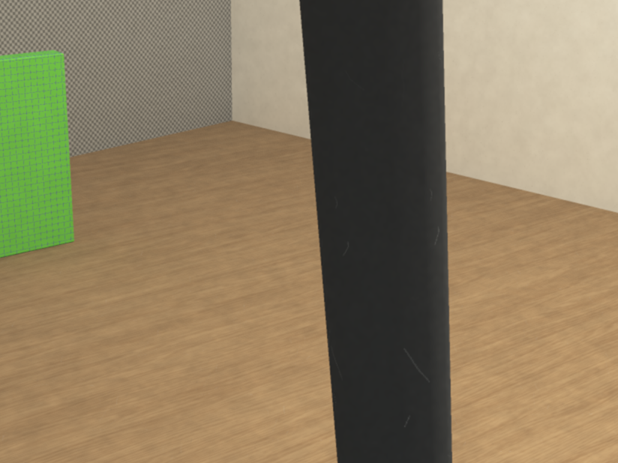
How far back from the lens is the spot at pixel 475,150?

It's about 4.23 meters away.

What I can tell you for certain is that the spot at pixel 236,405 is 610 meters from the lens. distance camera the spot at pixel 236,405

About 2.55 meters, going by the photo. Is 610 meters a typo?

